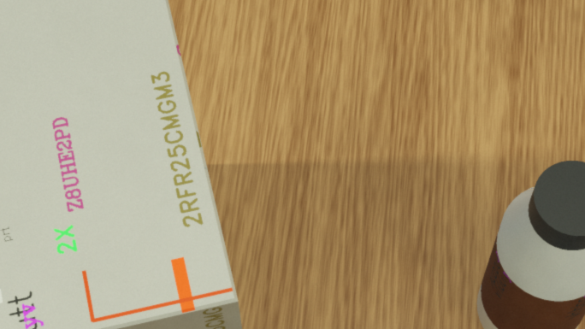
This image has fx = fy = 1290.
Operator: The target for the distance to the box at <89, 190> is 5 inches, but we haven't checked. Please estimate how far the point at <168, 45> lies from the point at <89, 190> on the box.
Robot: 2 inches
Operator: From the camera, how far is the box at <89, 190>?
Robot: 13.8 inches
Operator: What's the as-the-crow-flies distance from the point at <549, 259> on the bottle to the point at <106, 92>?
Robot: 7.4 inches
